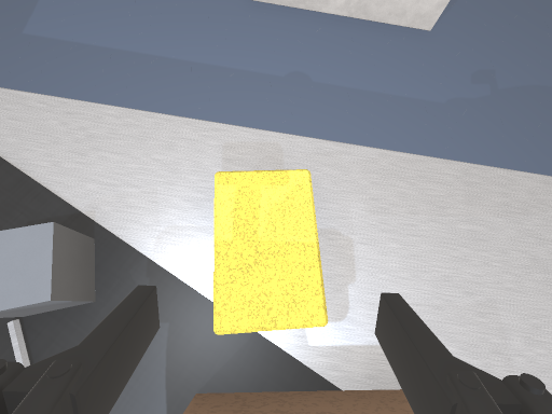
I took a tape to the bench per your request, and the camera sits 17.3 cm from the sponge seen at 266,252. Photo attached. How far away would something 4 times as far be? 69.2 cm
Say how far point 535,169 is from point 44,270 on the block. About 147.7 cm
